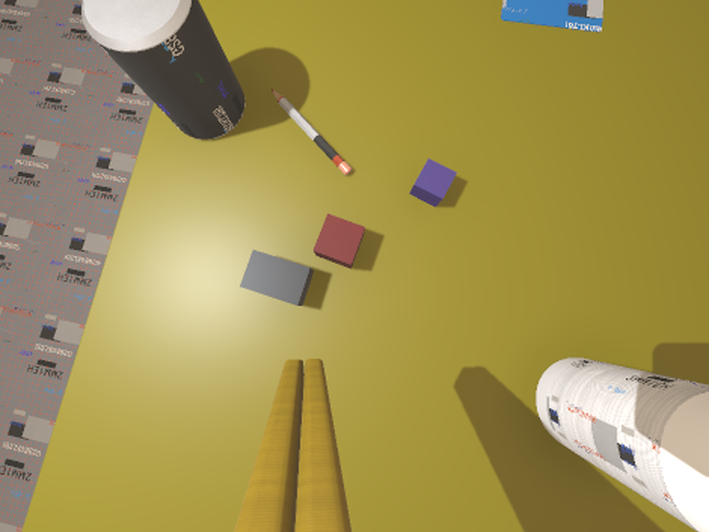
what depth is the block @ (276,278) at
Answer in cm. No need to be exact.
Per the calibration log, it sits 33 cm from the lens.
It's 33 cm.
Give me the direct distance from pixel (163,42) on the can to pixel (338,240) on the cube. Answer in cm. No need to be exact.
20 cm
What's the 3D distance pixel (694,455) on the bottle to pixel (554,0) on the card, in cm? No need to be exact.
I get 44 cm.
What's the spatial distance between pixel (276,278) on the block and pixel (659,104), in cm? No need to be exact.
It comes to 43 cm.
